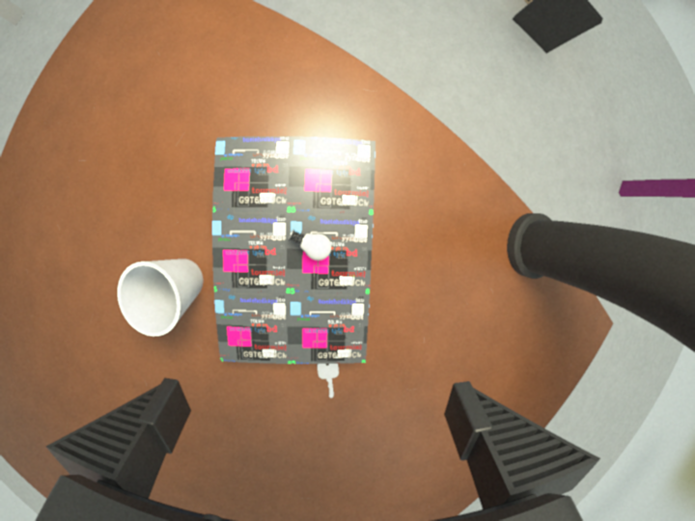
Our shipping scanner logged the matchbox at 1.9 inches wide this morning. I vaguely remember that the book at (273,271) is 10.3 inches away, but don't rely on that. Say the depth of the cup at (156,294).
11 inches

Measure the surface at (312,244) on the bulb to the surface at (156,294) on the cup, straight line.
7.1 inches

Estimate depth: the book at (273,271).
11.9 inches

